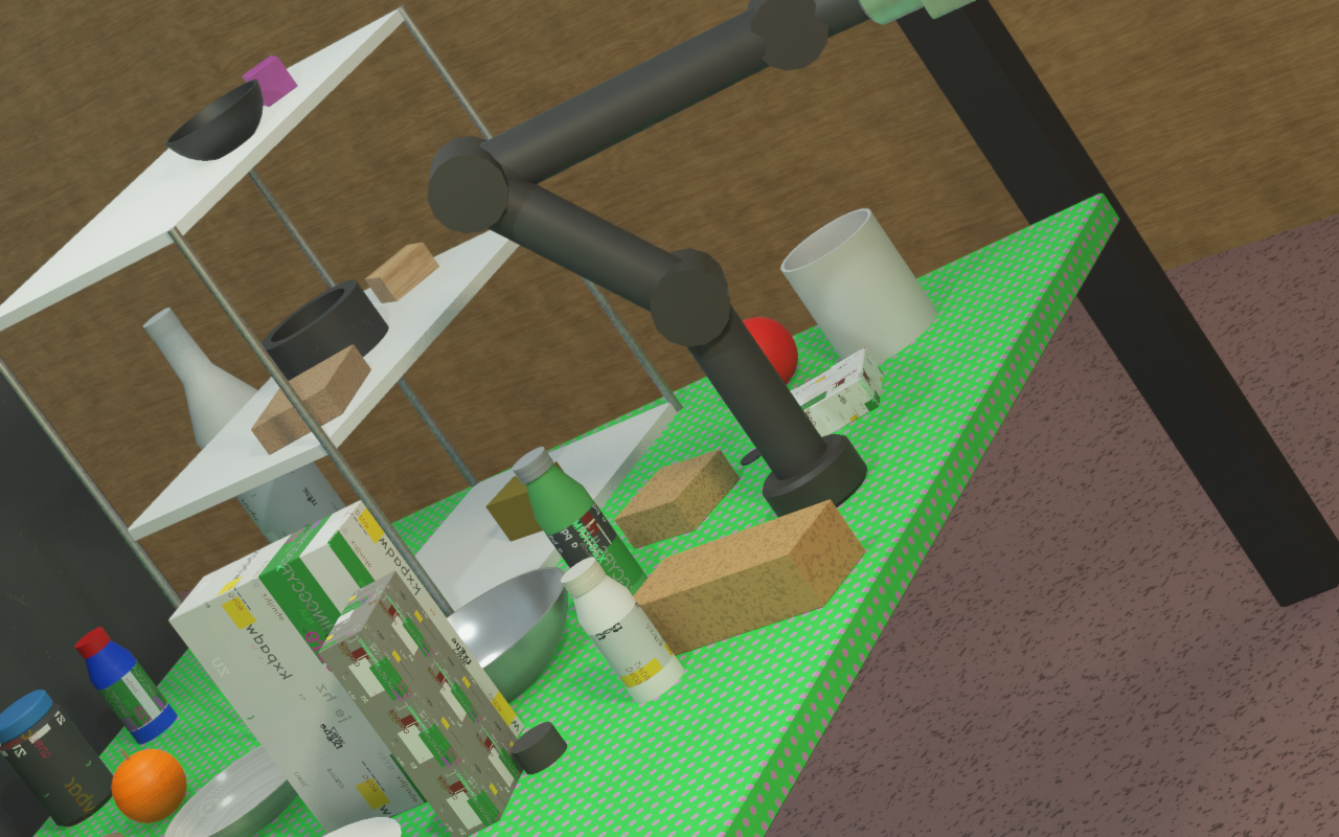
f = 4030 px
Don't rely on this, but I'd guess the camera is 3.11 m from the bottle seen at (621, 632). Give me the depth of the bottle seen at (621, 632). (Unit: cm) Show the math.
True span ~ 4.1 cm
Edges: (596, 645), (642, 612)
Span in pixels = sqrt((642 - 596)**2 + (645 - 612)**2) = 57 px
Depth = focal length * true span / span in pixels = 4030 * 4.1 / 57 = 289.9 cm
